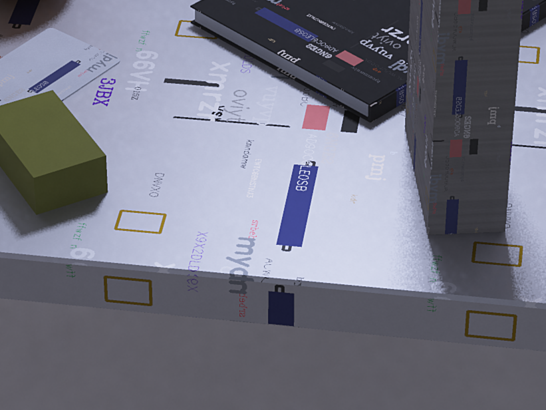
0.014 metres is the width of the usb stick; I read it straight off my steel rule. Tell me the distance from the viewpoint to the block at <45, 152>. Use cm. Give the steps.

Actual size ~ 4.6 cm
Edges: (9, 178), (81, 124)
Size in the image = sqrt((81 - 9)**2 + (178 - 124)**2) = 90 px
Focal length ~ 2340 px
Depth = focal length * actual size / size in the image = 2340 * 4.6 / 90 = 119.6 cm
